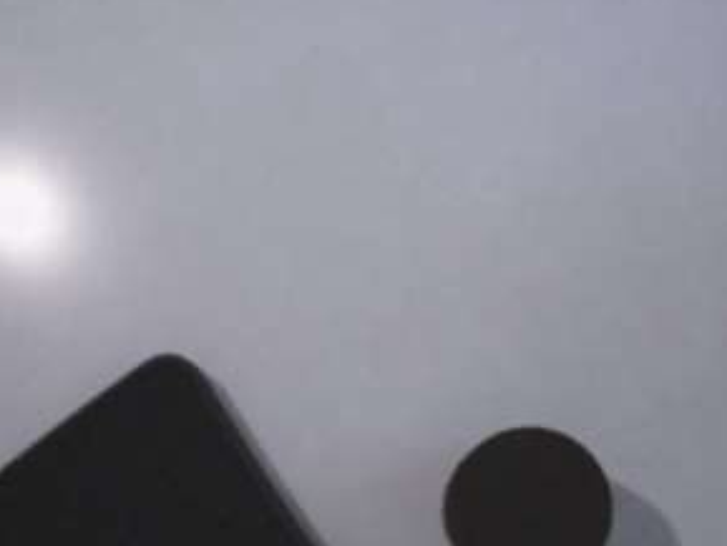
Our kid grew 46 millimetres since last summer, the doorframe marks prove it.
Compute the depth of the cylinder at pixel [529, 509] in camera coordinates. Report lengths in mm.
148 millimetres
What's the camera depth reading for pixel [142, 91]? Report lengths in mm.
212 millimetres
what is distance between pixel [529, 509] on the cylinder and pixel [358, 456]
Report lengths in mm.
46 millimetres
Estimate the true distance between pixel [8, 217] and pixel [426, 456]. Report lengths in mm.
140 millimetres
